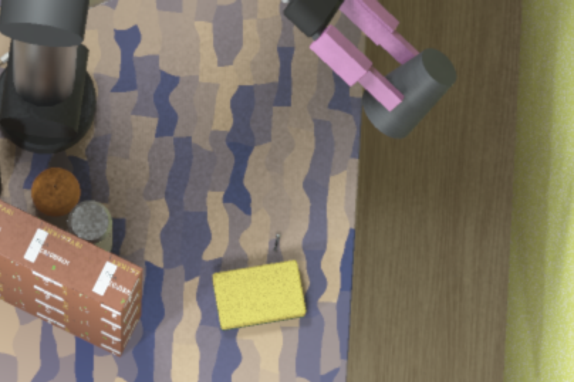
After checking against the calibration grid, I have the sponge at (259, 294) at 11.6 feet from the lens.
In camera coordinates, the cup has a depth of 10.8 feet.
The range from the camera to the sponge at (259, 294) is 11.6 feet.
